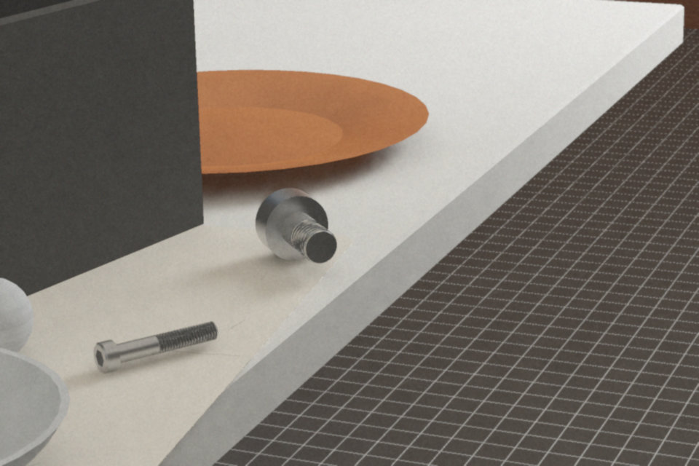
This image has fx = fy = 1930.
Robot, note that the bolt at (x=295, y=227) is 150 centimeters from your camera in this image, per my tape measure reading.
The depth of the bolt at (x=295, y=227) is 150 centimeters.
